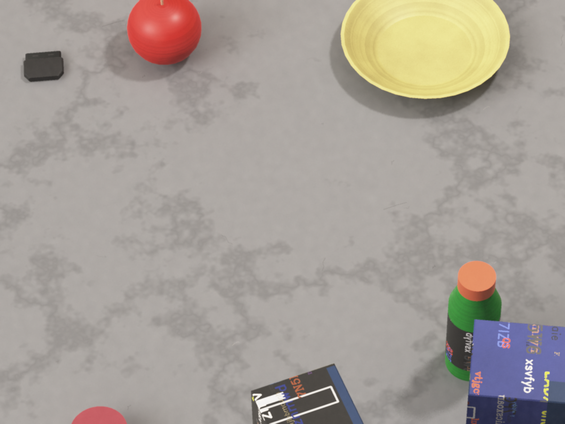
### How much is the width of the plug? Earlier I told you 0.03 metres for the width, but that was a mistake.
Close to 0.04 metres.

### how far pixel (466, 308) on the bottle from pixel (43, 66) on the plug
About 0.51 metres, straight-line.

